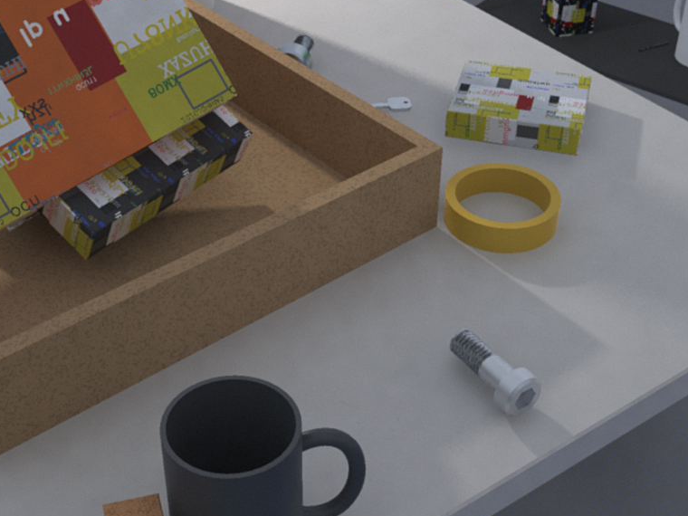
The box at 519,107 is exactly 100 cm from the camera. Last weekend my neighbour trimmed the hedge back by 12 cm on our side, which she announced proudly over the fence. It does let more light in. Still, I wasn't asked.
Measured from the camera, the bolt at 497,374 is 74.7 cm away.
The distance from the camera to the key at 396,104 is 104.5 cm.
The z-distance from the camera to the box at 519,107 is 100 cm.
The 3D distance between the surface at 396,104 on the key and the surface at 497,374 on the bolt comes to 36.7 cm.
